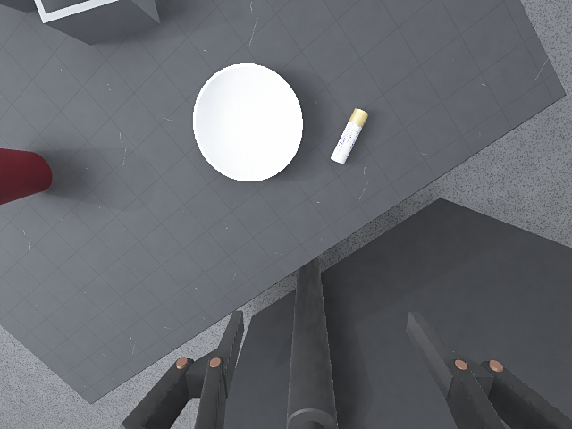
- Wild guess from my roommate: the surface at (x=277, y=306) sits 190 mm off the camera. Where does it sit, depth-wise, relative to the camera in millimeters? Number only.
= 1043
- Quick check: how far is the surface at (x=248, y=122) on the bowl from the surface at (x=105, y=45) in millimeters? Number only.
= 202
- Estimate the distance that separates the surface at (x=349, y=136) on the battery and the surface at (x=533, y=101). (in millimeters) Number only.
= 216
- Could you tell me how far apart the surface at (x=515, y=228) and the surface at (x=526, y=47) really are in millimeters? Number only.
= 463
